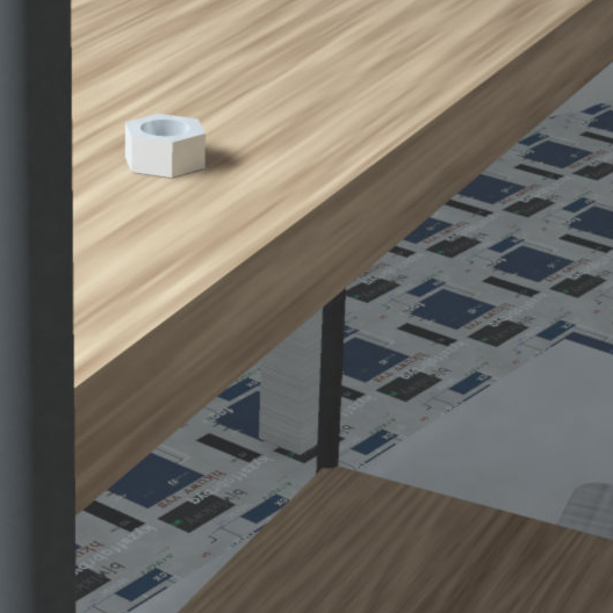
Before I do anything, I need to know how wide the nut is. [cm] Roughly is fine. Roughly 1 centimetre
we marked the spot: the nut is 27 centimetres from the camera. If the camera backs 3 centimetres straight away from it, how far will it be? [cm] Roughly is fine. 30 centimetres
